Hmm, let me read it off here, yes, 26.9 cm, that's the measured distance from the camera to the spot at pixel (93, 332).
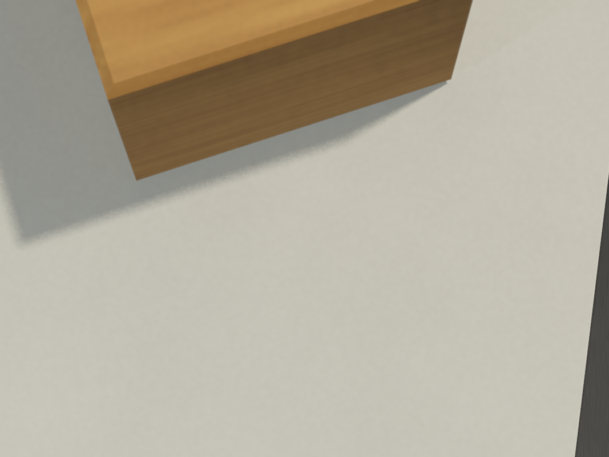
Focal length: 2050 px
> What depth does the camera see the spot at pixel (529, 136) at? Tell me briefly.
Depth: 27.4 cm.
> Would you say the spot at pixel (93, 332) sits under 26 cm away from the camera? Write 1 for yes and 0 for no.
0
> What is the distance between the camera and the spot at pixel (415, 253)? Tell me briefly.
The depth is 27.1 cm.
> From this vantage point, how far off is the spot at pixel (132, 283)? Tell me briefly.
Depth: 27 cm.
